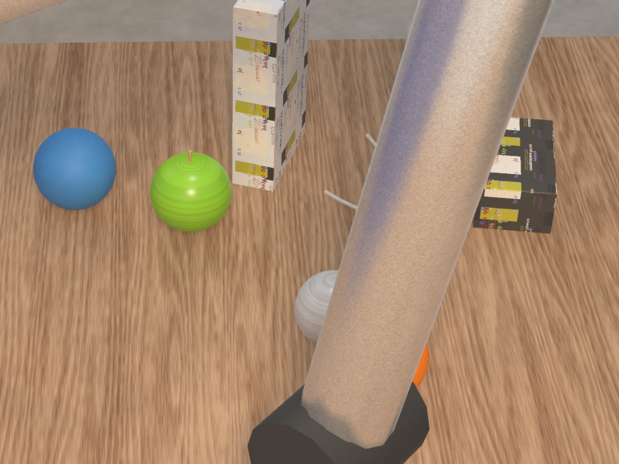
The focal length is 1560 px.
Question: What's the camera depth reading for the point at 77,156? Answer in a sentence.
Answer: The camera is 48.4 inches from the point at 77,156.

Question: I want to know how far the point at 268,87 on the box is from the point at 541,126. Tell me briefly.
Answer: About 9.5 inches apart.

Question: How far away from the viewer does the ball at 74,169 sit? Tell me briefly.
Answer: About 48.3 inches from the camera.

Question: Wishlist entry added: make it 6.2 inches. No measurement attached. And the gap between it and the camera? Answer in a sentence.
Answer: It's roughly 48.3 inches from the lens.

